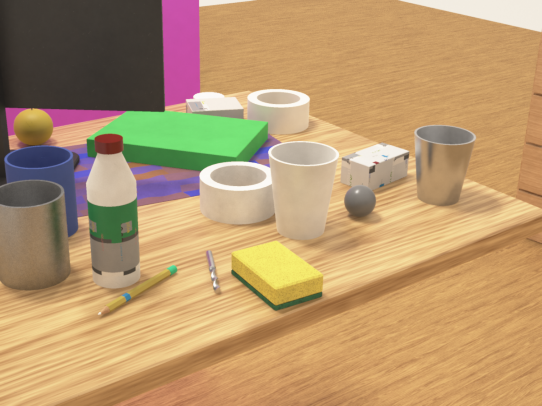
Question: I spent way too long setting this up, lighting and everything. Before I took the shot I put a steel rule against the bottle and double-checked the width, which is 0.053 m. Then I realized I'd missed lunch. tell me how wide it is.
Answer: 0.053 m.

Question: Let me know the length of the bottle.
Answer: 0.175 m.

